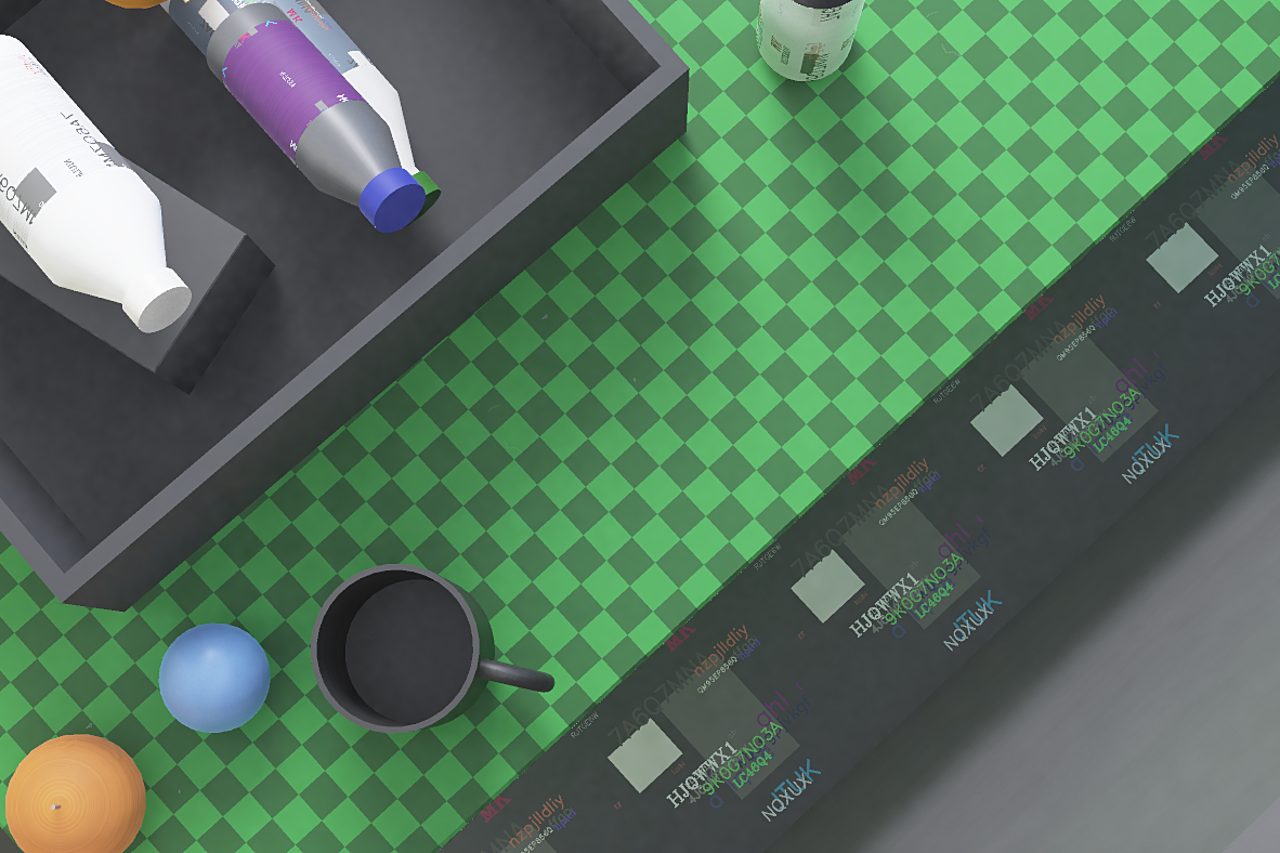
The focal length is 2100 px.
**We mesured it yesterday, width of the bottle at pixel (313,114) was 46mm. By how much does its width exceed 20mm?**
26mm

